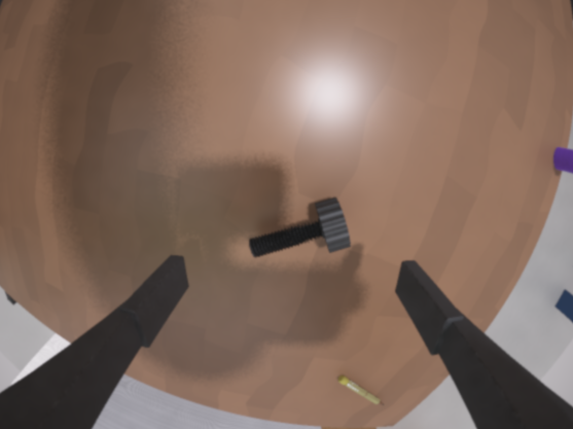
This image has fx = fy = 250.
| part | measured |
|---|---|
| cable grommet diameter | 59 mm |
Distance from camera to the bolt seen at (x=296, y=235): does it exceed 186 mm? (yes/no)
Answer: No
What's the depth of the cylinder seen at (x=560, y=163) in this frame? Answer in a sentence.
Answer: The cylinder seen at (x=560, y=163) has a depth from the camera of 121 mm.
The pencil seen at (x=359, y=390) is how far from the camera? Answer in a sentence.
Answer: The camera sees the pencil seen at (x=359, y=390) at a depth of 193 mm.
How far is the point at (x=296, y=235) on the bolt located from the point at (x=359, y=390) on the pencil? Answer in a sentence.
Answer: In the real scene, the point at (x=296, y=235) on the bolt and the point at (x=359, y=390) on the pencil are separated by 183 mm, point to point.
